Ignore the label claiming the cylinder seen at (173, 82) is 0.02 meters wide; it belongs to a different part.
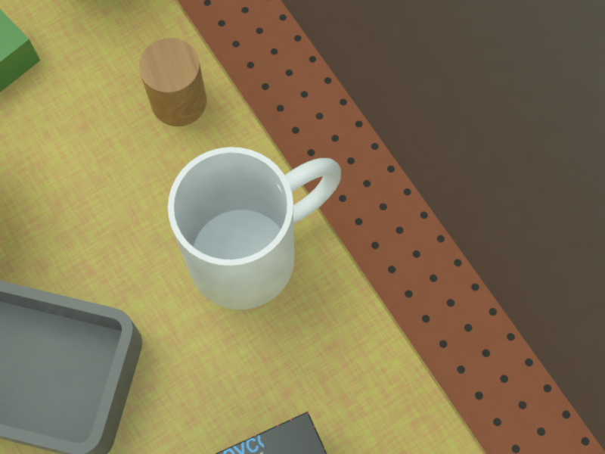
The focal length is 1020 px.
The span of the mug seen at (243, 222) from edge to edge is 0.07 meters.
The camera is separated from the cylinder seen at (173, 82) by 0.6 meters.
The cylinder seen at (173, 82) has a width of 0.03 meters.
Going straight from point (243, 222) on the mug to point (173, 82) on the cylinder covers 0.09 meters.
